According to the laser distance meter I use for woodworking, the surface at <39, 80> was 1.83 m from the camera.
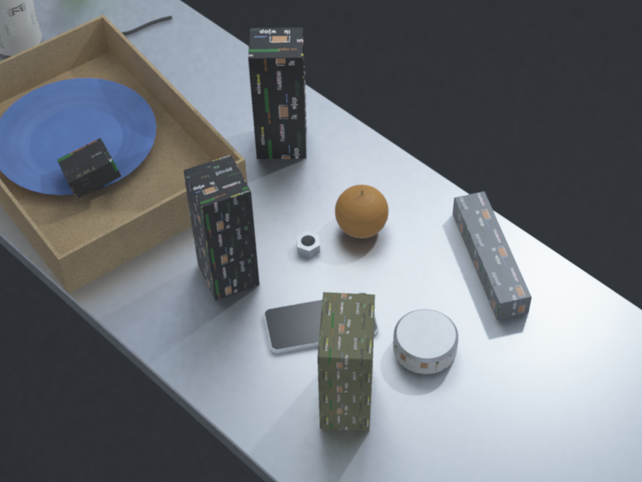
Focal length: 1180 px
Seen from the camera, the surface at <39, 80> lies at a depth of 1.83 m.
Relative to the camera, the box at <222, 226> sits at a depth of 1.46 m.
